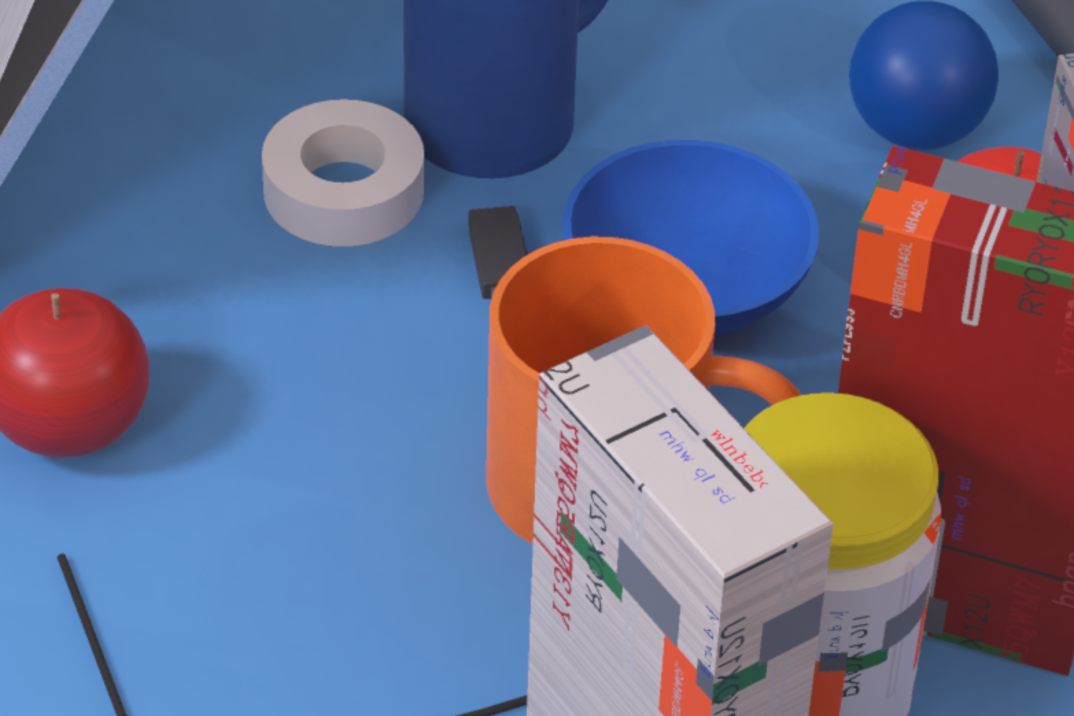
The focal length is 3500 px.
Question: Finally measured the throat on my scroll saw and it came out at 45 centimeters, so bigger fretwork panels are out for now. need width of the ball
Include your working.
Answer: Distance from the camera ≈ 132.1 cm
Edge pixels: (858, 108), (989, 42)
Apparent span = √((989 − 858)² + (108 − 42)²) = 147 px
Real span = distance from the camera × apparent span / focal length = 132.1 × 147 / 3500 = 5.5 cm
